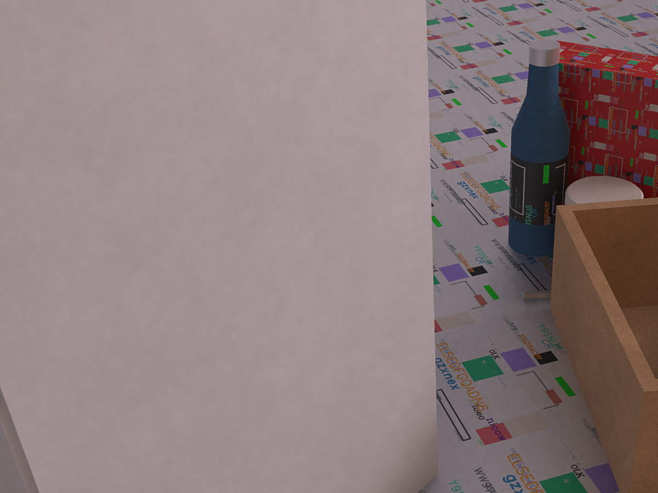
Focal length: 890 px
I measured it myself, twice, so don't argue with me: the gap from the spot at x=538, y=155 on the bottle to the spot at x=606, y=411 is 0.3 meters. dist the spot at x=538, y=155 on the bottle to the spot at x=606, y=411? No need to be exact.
0.3 meters.
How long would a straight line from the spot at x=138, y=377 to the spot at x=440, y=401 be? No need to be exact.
About 0.4 meters.
